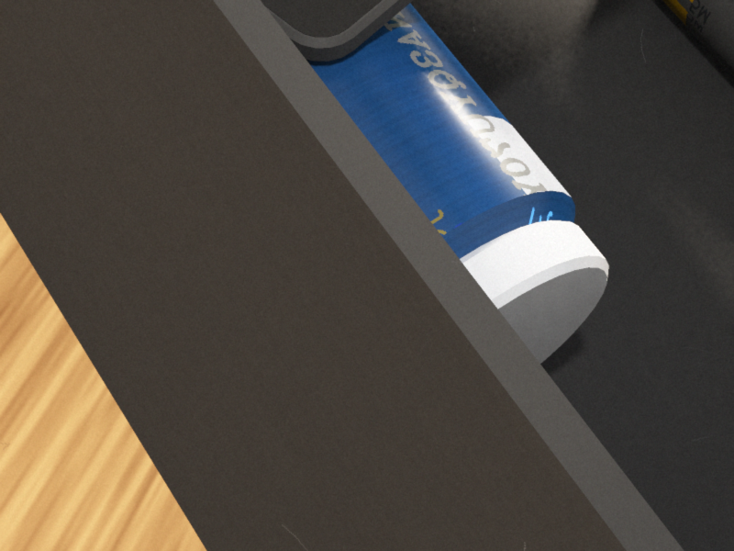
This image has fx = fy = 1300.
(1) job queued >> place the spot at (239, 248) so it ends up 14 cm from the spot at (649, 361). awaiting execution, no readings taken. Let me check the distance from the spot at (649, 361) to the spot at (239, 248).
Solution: 18.2 cm
